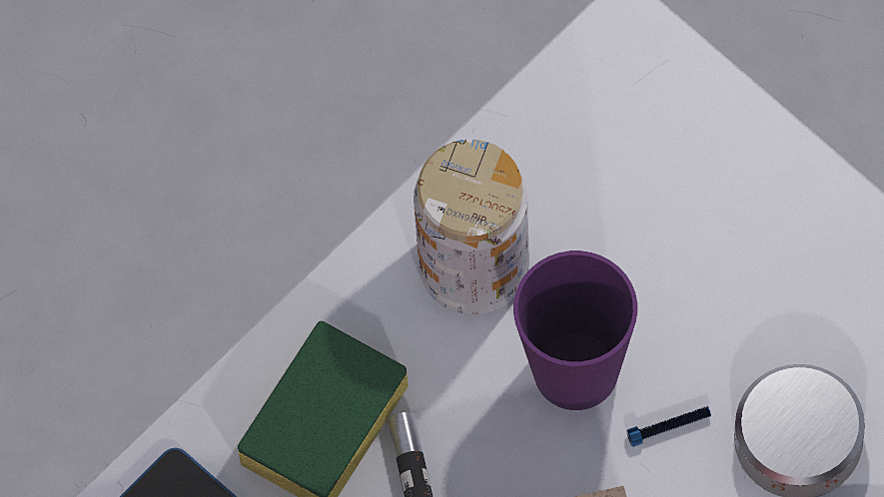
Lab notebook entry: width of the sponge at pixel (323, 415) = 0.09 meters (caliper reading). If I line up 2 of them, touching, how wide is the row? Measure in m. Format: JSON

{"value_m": 0.18}

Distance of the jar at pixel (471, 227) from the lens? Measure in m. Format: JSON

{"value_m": 4.6}

